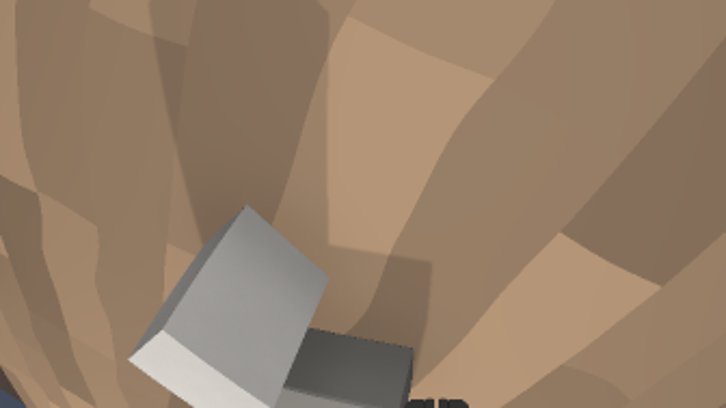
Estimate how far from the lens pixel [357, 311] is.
24.2 cm.

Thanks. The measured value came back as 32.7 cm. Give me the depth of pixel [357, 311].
32.7 cm.

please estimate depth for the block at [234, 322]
24.9 cm.

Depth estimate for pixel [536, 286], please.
26.9 cm.

